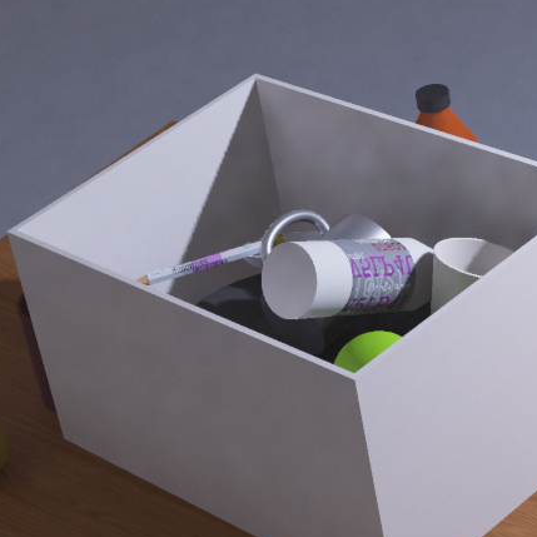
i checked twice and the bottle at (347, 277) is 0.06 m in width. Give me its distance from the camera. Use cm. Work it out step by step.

Actual size = 6.0 cm (as stated)
Opposite edges: (346, 240), (349, 314)
Size in pixels = sqrt((349 - 346)^2 + (314 - 240)^2) = 74 px
Focal length ≈ 2240 px
Depth = focal length * actual size / size in pixels = 2240 * 6.0 / 74 = 181.6 cm
